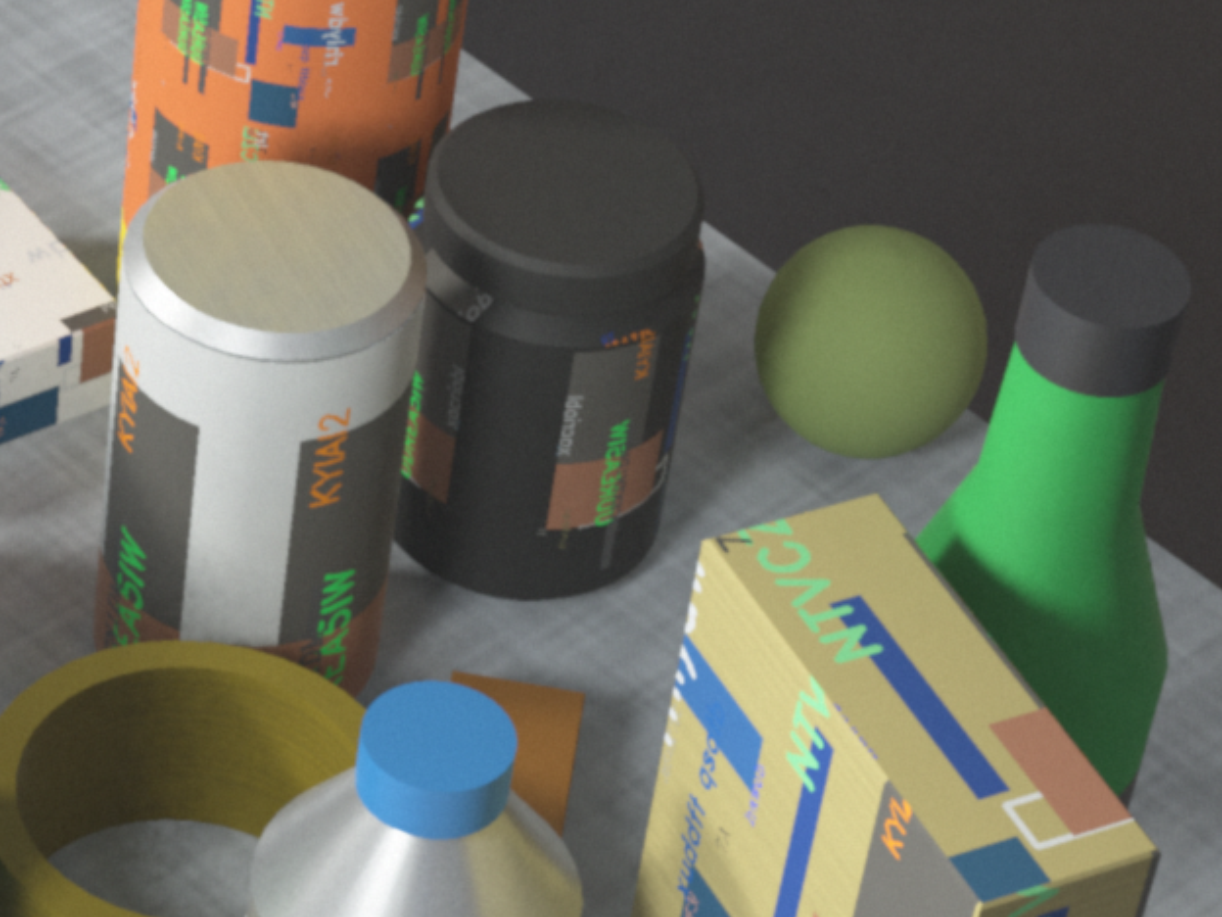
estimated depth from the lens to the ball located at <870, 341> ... 1.21 m
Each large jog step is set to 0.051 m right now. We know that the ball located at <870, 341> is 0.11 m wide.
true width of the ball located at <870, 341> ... 0.11 m
